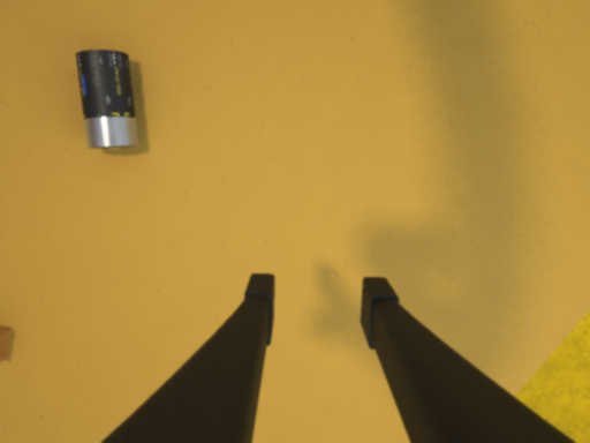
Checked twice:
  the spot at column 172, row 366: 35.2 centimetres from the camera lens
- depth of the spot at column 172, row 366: 35.2 centimetres
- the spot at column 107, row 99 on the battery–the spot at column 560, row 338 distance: 39.2 centimetres
